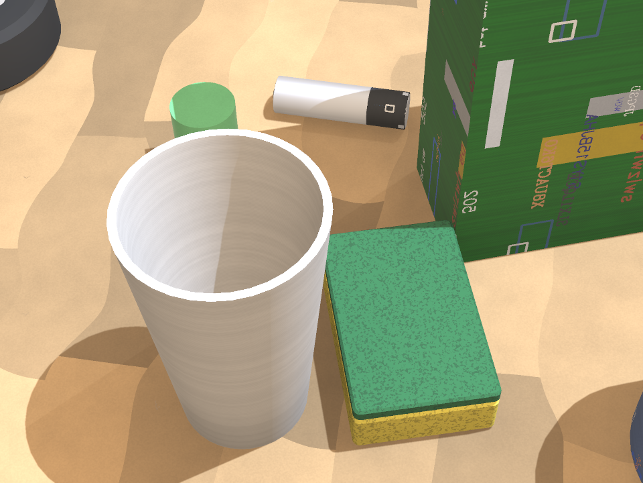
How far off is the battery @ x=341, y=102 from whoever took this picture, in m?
0.509 meters
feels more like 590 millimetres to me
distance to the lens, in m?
0.509 meters
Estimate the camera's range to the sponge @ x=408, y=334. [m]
0.412 meters
